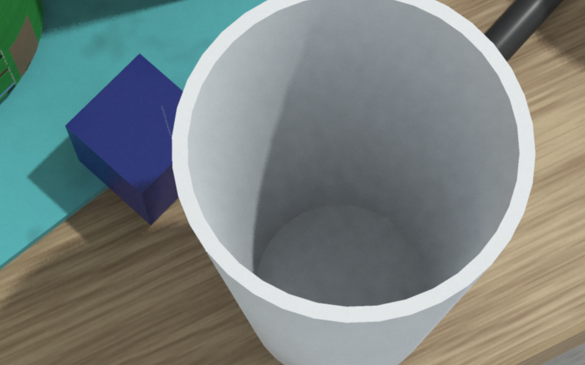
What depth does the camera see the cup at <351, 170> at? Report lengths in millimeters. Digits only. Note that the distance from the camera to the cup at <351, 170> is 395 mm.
395
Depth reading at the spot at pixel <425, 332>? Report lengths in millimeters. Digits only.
353
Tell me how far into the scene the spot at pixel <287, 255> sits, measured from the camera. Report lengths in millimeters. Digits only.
411
